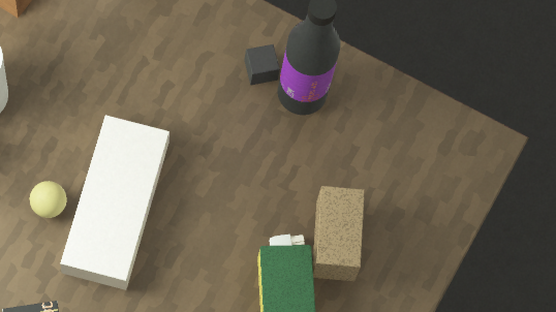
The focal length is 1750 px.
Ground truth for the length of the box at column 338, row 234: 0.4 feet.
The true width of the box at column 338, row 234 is 0.2 feet.
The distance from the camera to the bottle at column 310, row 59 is 7.4 feet.
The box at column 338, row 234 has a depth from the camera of 7.6 feet.
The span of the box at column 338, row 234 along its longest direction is 0.4 feet.
